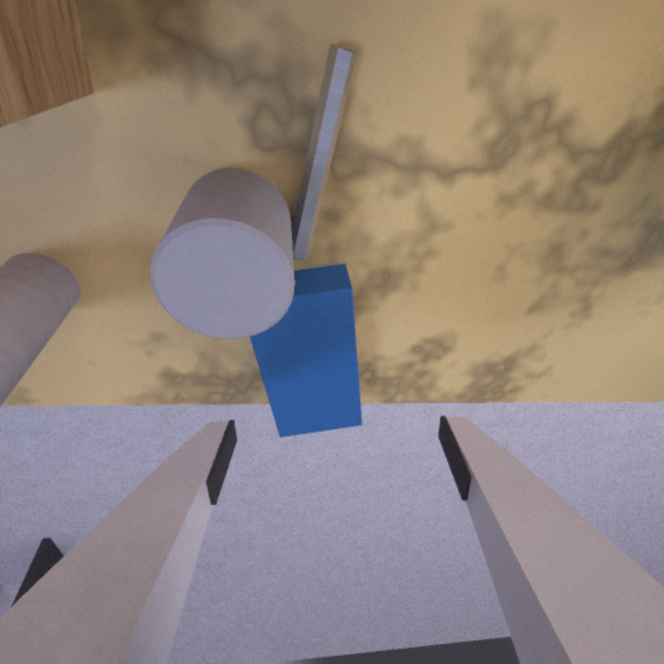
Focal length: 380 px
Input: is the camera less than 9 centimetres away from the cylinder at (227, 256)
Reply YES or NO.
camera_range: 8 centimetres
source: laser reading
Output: YES
